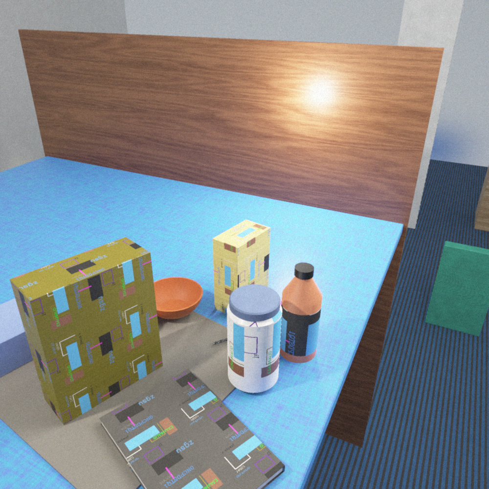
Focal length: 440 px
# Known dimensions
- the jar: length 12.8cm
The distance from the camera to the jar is 48.5cm.
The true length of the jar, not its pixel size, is 12.8cm.
